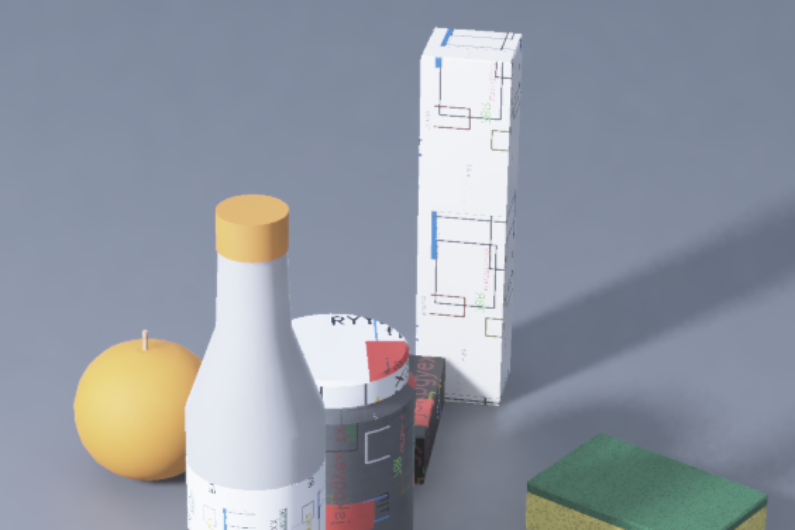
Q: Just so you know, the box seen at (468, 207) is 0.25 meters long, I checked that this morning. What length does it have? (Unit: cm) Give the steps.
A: Real size ≈ 25.0 cm (from the question)
No estimate is needed, so the answer is 25.0 cm.
